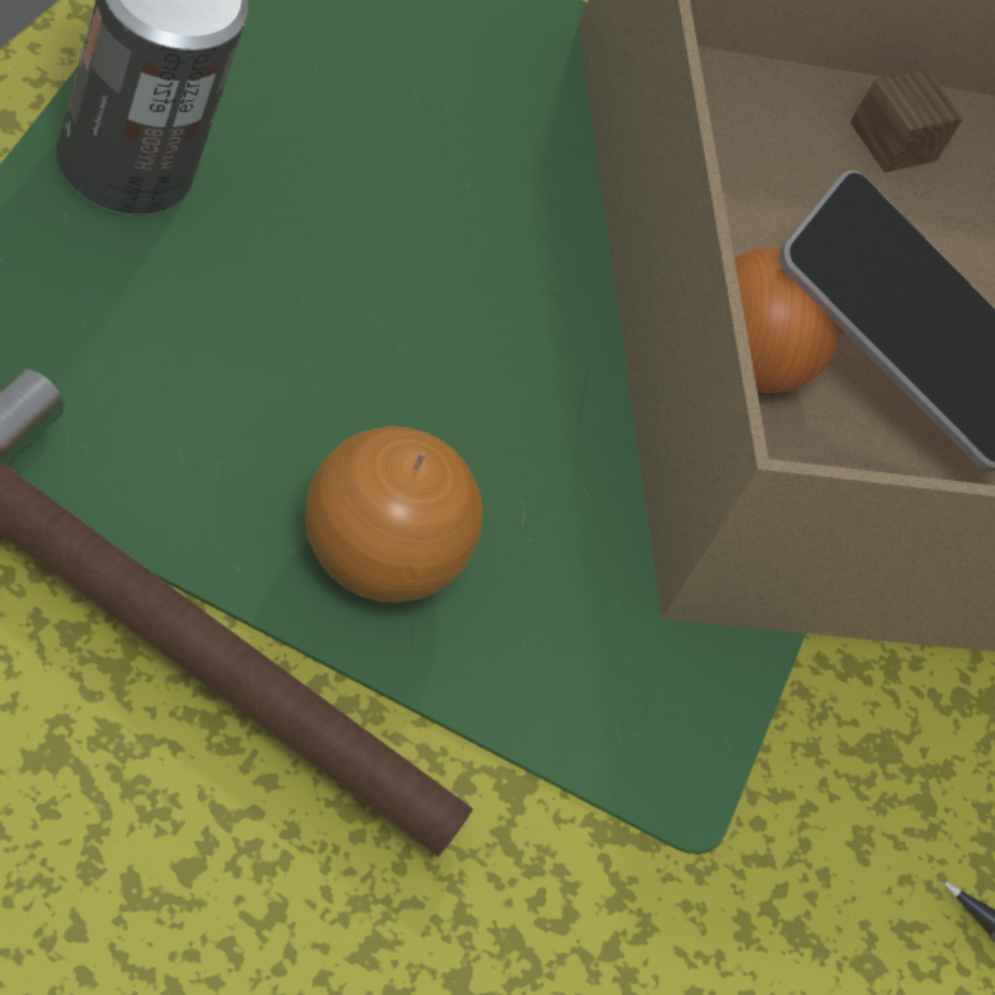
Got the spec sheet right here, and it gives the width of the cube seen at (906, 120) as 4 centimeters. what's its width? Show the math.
Real span = 4.0 cm (given)
Answer: 4.0 cm
